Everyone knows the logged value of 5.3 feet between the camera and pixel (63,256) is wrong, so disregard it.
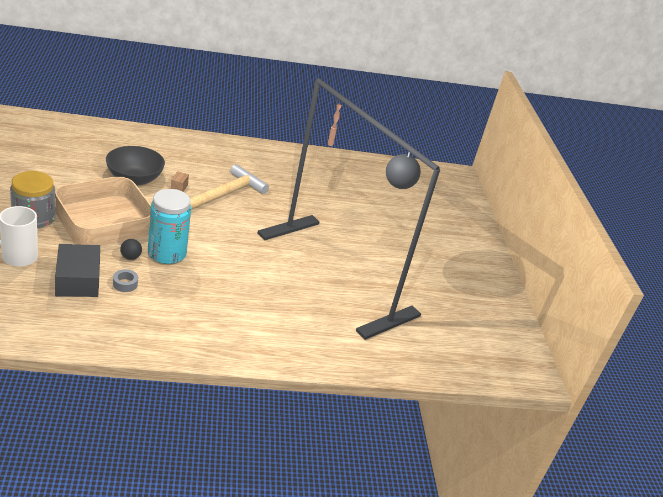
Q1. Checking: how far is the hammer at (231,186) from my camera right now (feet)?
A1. roughly 6.4 feet

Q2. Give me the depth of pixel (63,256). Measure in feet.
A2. roughly 5.2 feet

